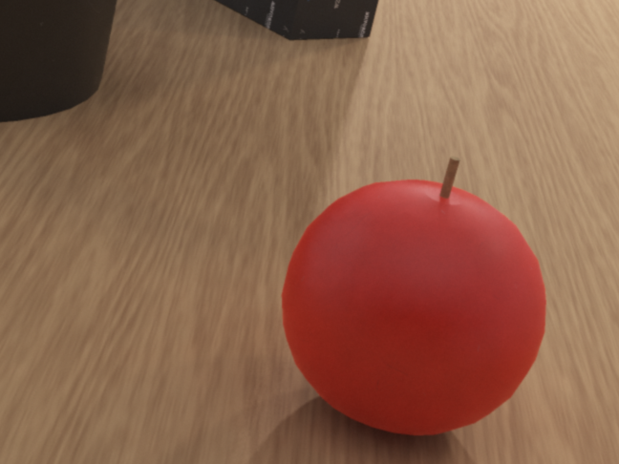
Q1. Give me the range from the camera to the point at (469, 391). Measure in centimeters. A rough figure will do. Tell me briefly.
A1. About 32 centimetres from the camera.

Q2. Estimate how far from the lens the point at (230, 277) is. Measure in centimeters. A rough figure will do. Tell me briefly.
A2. Its depth is about 41 centimetres.

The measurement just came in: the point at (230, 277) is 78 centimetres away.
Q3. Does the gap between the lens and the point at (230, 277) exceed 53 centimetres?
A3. yep

